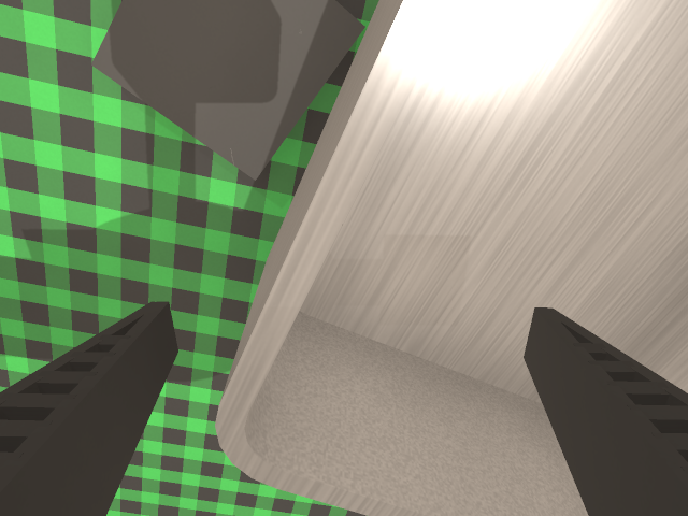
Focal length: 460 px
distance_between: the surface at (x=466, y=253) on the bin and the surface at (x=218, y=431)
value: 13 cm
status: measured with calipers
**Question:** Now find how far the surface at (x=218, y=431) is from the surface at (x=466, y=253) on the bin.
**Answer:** 13 cm

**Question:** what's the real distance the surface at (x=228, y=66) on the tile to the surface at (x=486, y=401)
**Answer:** 19.4 cm

